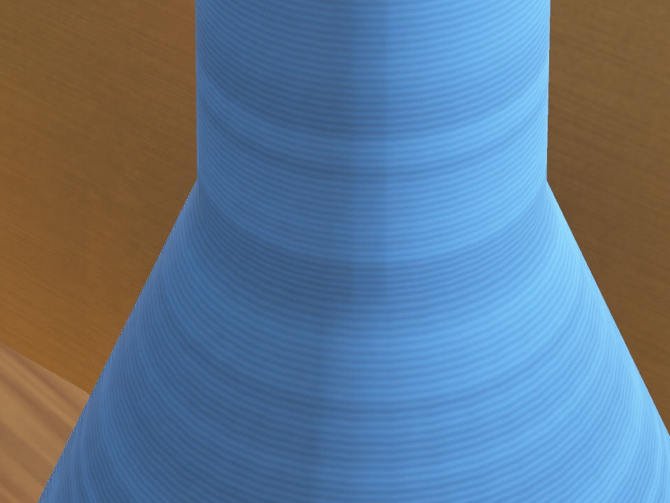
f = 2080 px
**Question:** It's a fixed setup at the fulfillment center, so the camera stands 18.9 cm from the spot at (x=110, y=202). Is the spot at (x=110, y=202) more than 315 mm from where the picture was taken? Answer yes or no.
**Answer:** no

